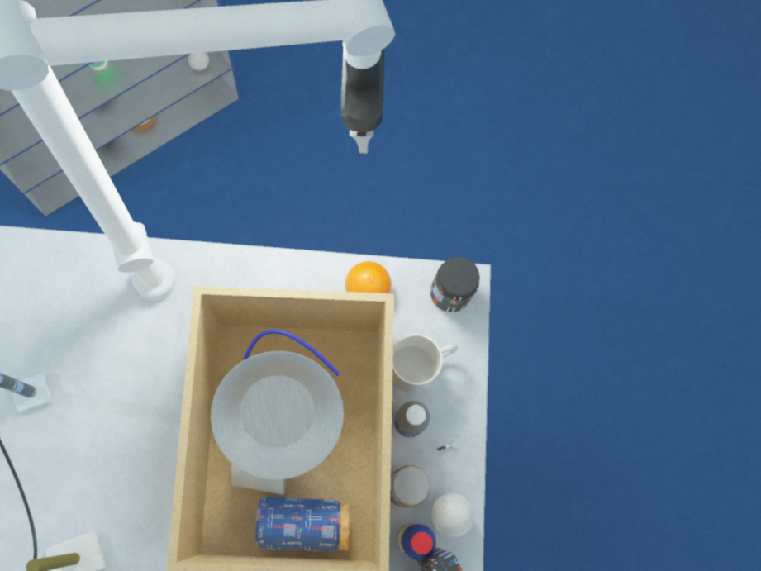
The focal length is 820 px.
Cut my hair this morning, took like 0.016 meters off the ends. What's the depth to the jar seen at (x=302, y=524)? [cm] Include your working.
True size ≈ 14.2 cm
Edge pixels: (256, 522), (349, 526)
Size in pixels = √((349 - 256)² + (526 - 522)²) = 93 px
Depth = focal length × true size / size in pixels = 820 × 14.2 / 93 = 125.2 cm
